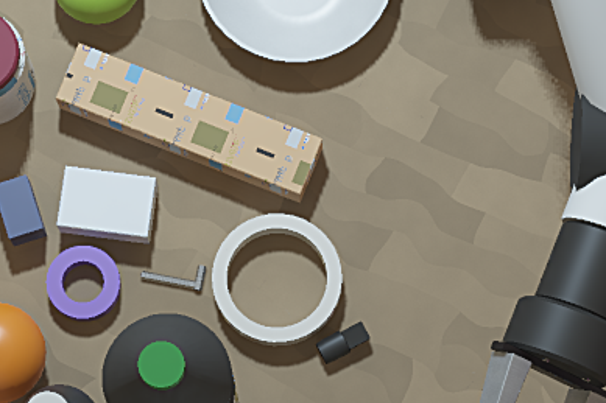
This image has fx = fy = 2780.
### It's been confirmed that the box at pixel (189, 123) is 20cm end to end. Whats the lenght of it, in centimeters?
The overall length of the box at pixel (189, 123) works out to 20 cm.

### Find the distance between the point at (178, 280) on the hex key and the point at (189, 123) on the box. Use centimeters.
The straight-line distance between the point at (178, 280) on the hex key and the point at (189, 123) on the box is 12 cm.

